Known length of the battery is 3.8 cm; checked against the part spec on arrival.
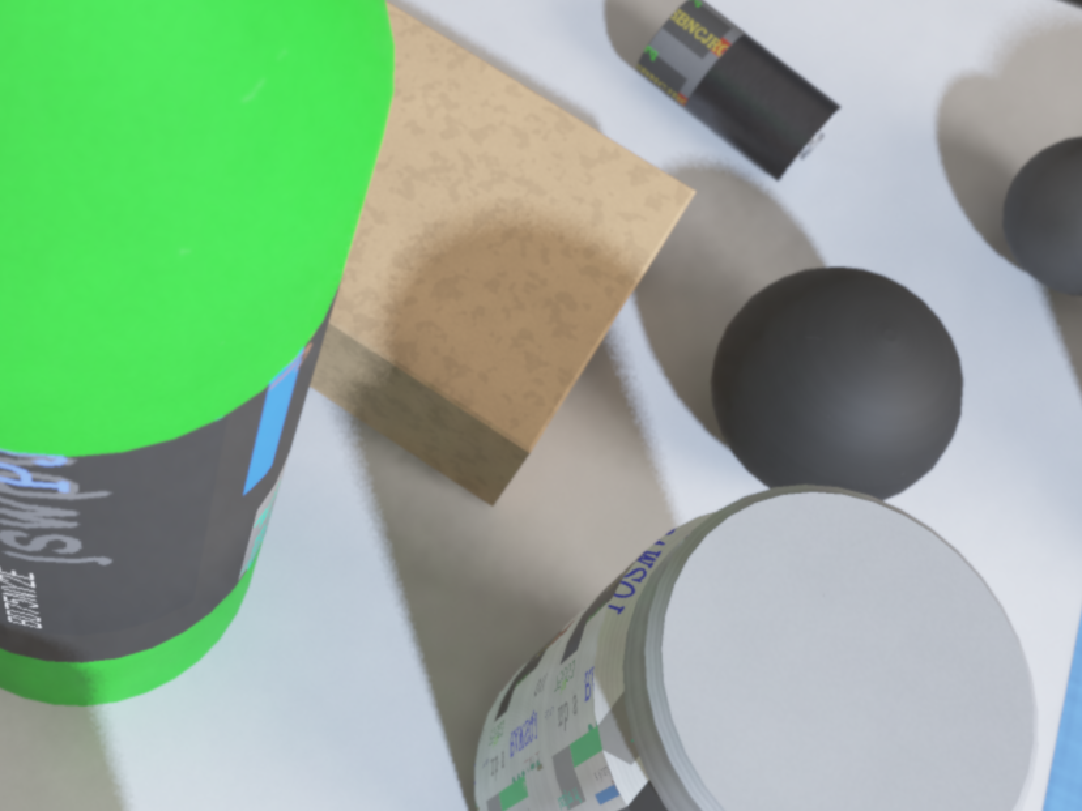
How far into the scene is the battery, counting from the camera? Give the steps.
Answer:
Physical span: about 3.8 cm (as stated)
Edge pixels: (660, 28), (815, 148)
Apparent span = sqrt((815 - 660)^2 + (148 - 28)^2) = 196 px
Focal length: about 1490 px
Depth = focal length * physical span / apparent span = 1490 * 3.8 / 196 = 28.9 cm
